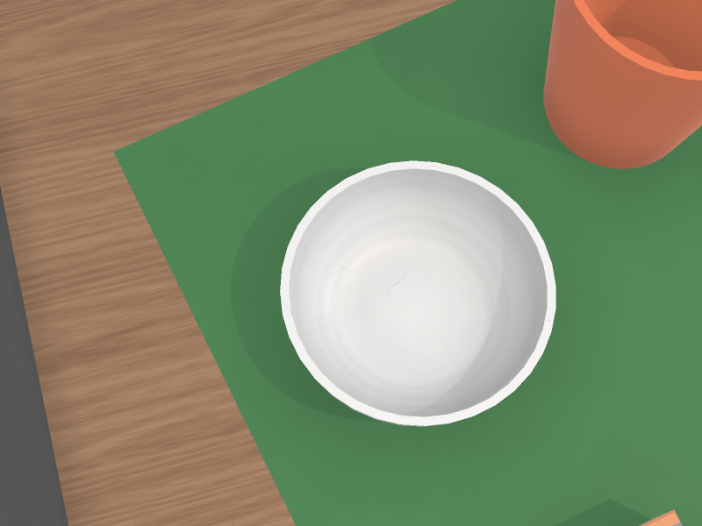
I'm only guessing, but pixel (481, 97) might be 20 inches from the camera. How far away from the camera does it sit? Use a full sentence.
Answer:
The camera sees pixel (481, 97) at a depth of 19.3 inches.
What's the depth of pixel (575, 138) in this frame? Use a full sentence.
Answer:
The distance from the camera to pixel (575, 138) is 18.5 inches.
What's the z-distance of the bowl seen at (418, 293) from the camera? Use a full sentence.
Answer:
The camera depth at the bowl seen at (418, 293) is 18.1 inches.
